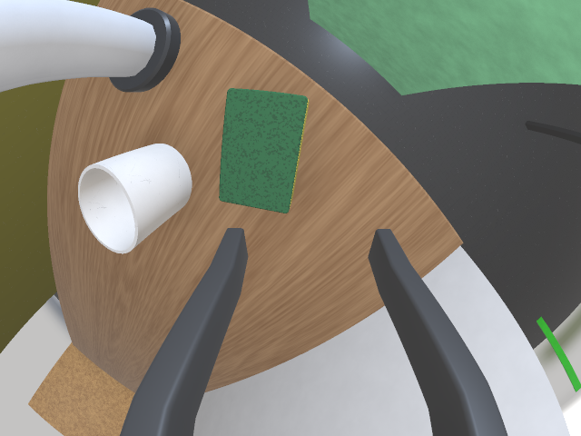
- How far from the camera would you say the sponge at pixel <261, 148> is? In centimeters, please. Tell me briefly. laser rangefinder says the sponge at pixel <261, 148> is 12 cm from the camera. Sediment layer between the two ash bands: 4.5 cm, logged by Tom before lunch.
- That's 12 cm.
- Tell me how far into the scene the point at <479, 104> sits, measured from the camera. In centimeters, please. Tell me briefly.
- The camera is 59.5 cm from the point at <479, 104>.
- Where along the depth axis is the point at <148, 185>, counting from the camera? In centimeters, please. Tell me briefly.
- The camera is 11.1 cm from the point at <148, 185>.
